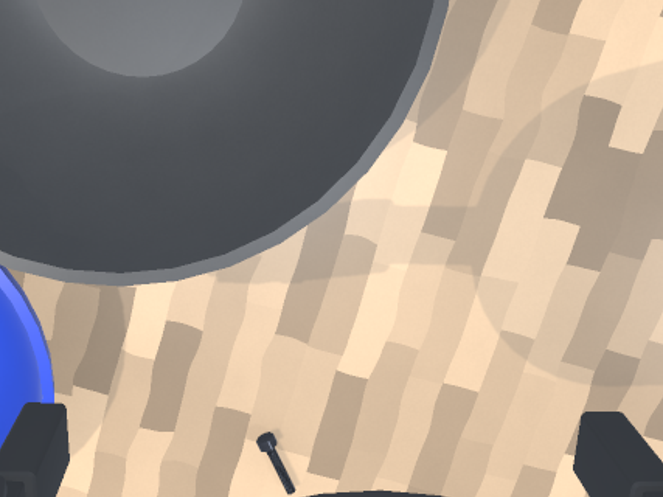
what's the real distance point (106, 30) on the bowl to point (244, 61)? Measured point to point, point (106, 30) on the bowl and point (244, 61) are 3.6 cm apart.
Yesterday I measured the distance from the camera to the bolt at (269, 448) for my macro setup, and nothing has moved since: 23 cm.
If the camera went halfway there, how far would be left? That would be 11.5 cm.
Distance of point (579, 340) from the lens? Relative to the camera, point (579, 340) sits at a depth of 23.4 cm.
